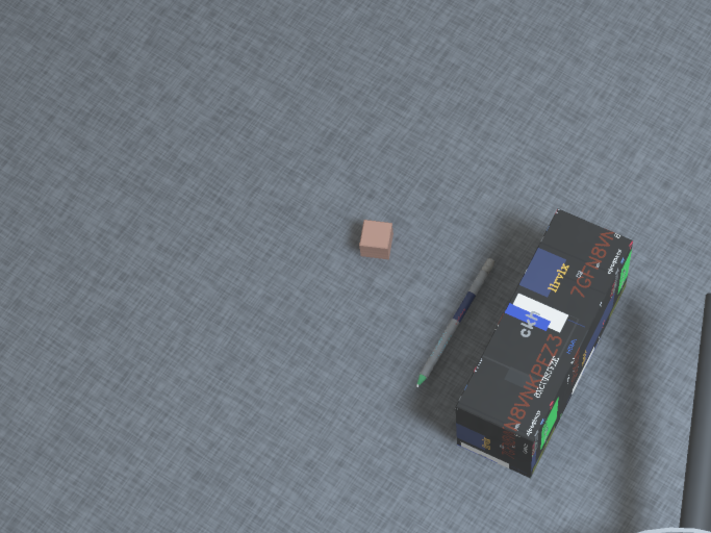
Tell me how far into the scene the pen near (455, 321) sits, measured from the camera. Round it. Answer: 1.5 meters
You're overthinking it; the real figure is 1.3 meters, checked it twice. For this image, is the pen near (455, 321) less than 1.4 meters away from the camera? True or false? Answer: True
